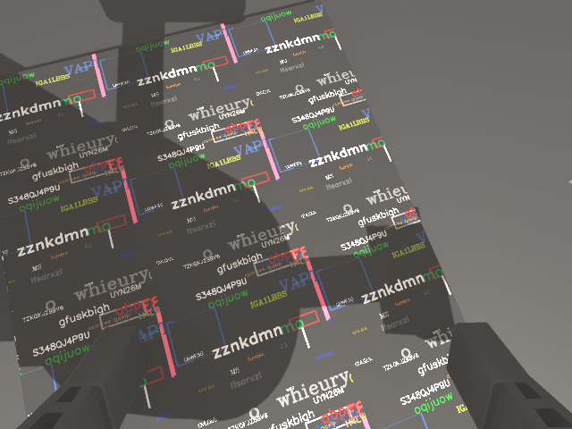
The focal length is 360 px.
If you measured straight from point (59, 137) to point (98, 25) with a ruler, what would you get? 2.6 inches
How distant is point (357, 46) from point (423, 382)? 6.1 inches
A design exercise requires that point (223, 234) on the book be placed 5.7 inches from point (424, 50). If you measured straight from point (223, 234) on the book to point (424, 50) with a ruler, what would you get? 5.5 inches
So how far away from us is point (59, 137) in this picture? 5.9 inches
